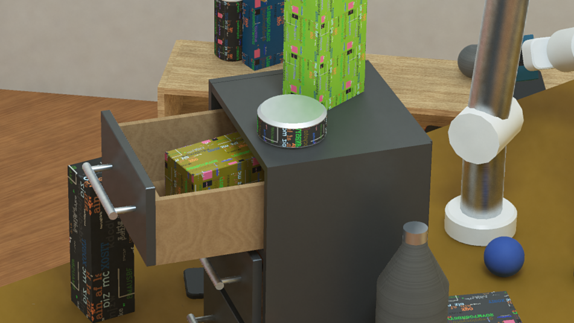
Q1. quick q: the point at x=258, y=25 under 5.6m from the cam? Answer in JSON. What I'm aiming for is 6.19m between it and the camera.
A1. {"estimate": true}

